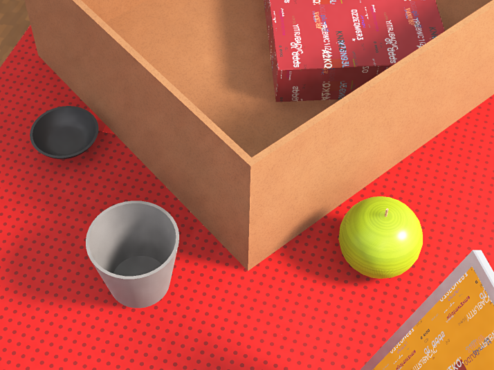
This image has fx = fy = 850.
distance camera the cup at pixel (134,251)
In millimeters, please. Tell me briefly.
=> The camera sees the cup at pixel (134,251) at a depth of 857 mm.
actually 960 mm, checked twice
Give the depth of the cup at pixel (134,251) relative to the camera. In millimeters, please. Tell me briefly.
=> Seen from the camera, the cup at pixel (134,251) lies at a depth of 960 mm.
